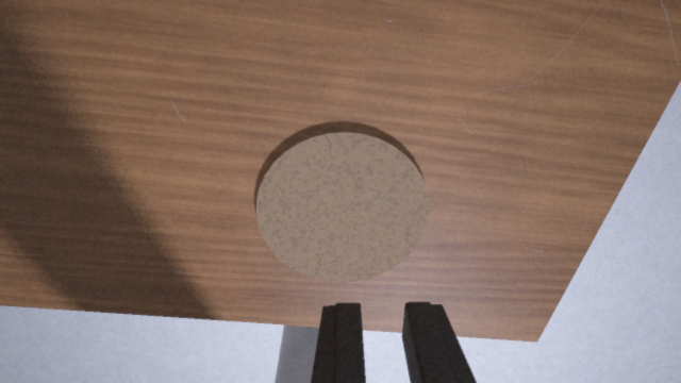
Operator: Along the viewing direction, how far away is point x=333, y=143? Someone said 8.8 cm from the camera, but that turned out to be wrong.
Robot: 16.4 cm.
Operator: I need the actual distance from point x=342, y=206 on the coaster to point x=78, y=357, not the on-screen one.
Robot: 166.7 cm.
